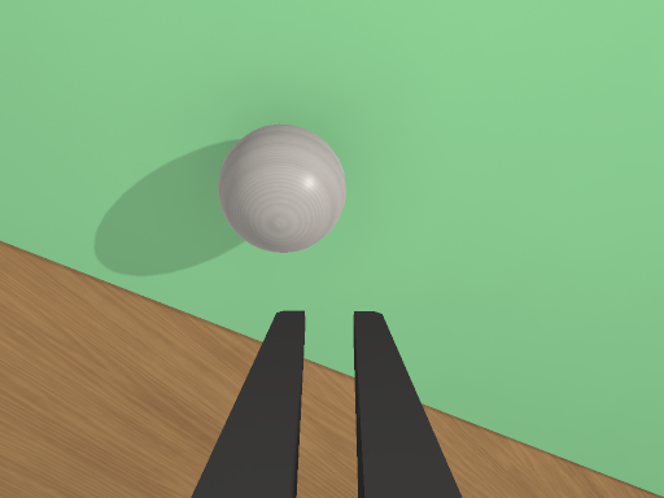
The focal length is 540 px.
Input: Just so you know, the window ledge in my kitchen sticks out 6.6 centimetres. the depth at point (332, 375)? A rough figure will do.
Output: approx. 25 centimetres
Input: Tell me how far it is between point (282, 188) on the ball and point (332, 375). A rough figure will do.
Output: approx. 13 centimetres
